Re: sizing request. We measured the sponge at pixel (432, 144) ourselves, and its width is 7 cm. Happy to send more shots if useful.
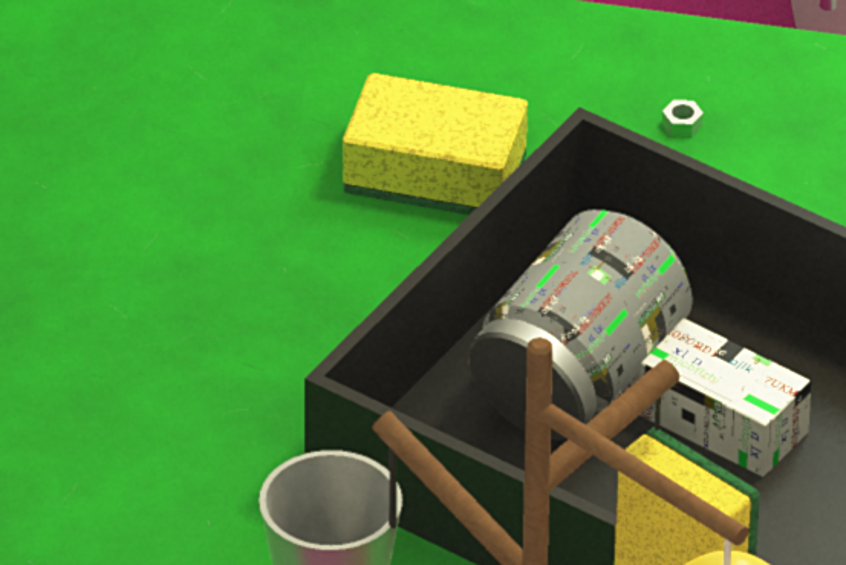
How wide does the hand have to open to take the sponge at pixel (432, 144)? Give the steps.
Real size ≈ 7.0 cm (given)
So the width is 7.0 cm.
